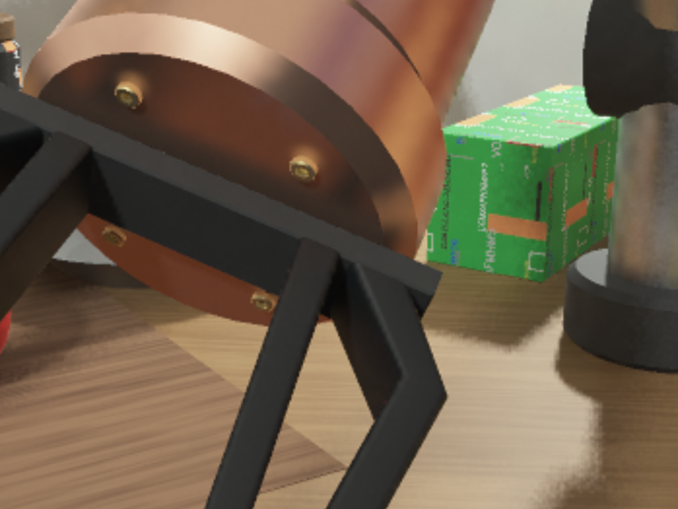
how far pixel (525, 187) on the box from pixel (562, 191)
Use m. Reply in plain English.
Going straight from pixel (525, 187) on the box to pixel (562, 191) covers 0.025 m.

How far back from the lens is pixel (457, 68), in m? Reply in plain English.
In camera coordinates, pixel (457, 68) has a depth of 0.246 m.

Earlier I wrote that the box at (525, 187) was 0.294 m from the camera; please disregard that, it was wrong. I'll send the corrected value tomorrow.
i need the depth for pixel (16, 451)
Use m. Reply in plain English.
Seen from the camera, pixel (16, 451) lies at a depth of 0.449 m.

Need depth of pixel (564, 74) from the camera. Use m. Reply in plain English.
Along the camera's viewing axis, pixel (564, 74) is 1.014 m out.

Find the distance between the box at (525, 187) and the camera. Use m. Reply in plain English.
The box at (525, 187) is at a depth of 0.649 m.

